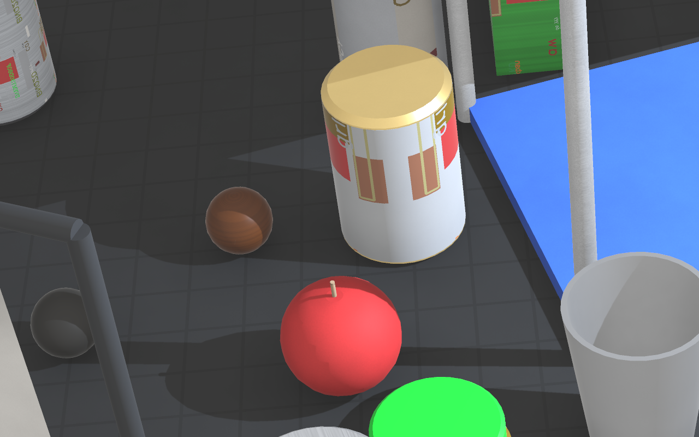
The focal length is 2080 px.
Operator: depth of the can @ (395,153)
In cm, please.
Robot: ~115 centimeters
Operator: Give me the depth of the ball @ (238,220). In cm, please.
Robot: ~120 centimeters
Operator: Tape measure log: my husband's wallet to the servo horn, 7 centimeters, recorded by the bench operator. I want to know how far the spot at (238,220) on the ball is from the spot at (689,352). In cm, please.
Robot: ~31 centimeters
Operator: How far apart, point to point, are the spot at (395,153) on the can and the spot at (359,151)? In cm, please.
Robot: ~2 centimeters
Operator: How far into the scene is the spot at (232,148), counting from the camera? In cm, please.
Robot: ~131 centimeters
